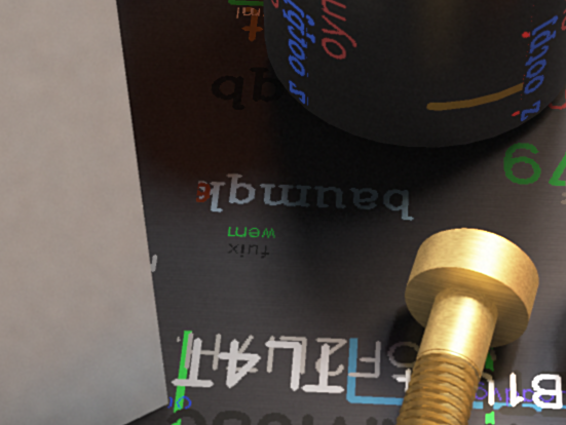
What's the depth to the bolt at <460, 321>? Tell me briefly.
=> Approximately 388 millimeters.
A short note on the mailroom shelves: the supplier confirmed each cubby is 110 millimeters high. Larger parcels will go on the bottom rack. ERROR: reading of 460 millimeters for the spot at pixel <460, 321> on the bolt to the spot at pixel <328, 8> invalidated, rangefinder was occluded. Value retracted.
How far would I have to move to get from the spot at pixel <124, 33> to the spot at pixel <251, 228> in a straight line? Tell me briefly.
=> Close to 82 millimeters.
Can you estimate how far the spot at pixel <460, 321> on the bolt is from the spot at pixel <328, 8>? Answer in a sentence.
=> It comes to 88 millimeters.
